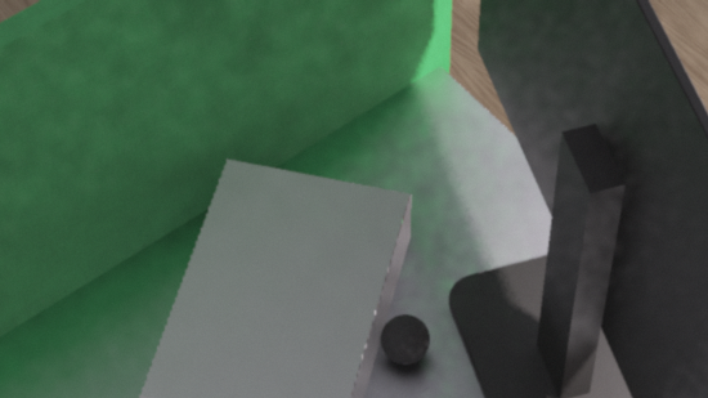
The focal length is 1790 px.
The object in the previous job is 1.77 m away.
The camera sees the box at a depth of 1.4 m.
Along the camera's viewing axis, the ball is 1.41 m out.
